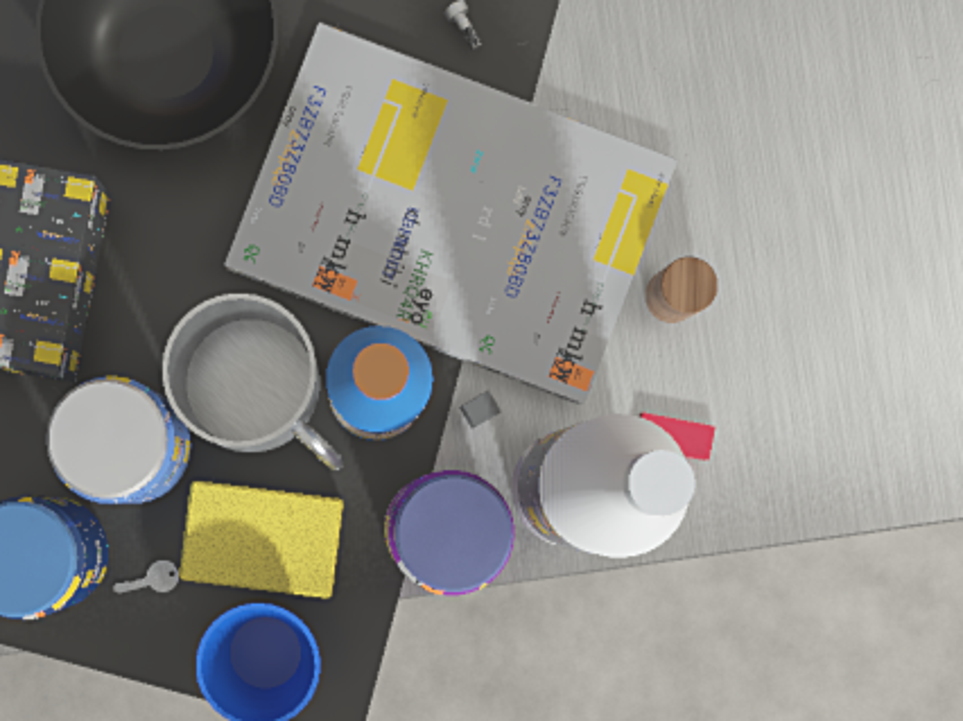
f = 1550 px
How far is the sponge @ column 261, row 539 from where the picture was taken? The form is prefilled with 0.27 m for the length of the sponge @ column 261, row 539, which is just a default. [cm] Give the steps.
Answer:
True size ≈ 9.3 cm
Edges: (187, 530), (335, 548)
Size in pixels = √((335 - 187)² + (548 - 530)²) = 149 px
Depth = focal length × true size / size in pixels = 1550 × 9.3 / 149 = 96.7 cm
